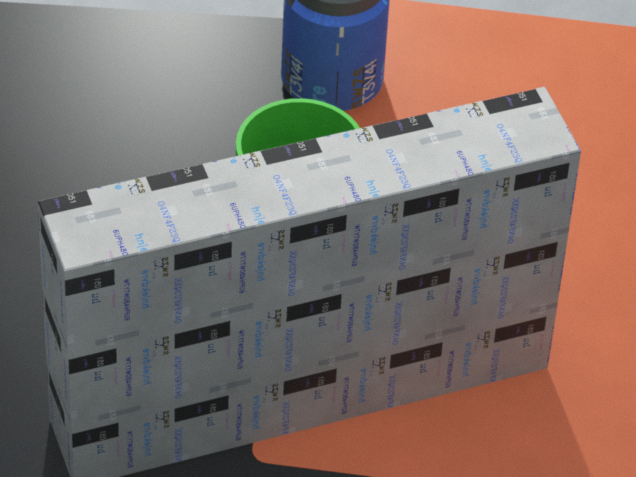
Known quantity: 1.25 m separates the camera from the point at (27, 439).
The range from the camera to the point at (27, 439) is 1.25 m.
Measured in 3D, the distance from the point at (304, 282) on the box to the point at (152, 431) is 0.1 m.
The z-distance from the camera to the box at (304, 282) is 1.18 m.
